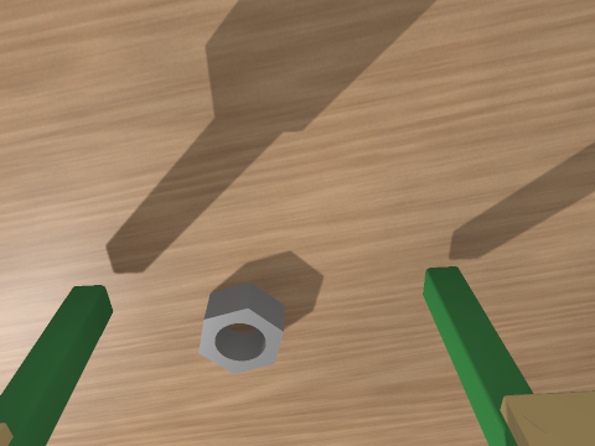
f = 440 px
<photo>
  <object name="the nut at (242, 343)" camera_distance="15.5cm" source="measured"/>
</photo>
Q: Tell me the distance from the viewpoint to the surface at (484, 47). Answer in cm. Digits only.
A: 11.4
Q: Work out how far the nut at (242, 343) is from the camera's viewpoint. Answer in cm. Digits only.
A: 15.5
